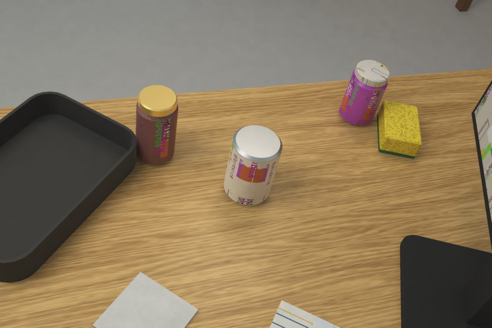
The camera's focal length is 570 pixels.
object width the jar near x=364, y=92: 6.2 cm.
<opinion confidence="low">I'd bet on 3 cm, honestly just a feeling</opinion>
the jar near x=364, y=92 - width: 6.2 cm.
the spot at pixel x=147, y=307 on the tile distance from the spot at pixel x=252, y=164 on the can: 24.4 cm.
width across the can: 7.2 cm.
